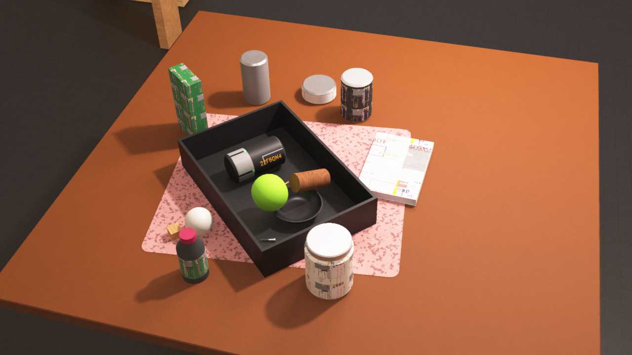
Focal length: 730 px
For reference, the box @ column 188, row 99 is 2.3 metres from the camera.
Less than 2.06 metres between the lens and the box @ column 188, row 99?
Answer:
nope
